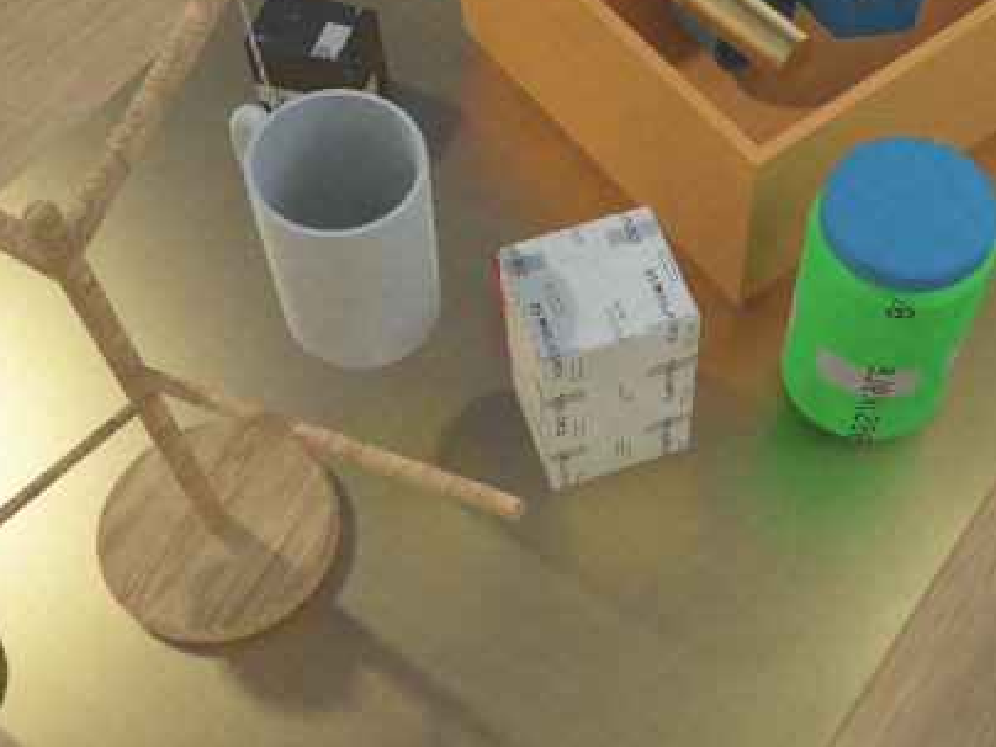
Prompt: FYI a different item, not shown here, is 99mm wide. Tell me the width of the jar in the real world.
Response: about 83mm

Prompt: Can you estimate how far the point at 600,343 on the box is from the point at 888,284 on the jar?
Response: about 128mm

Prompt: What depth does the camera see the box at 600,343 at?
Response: about 623mm

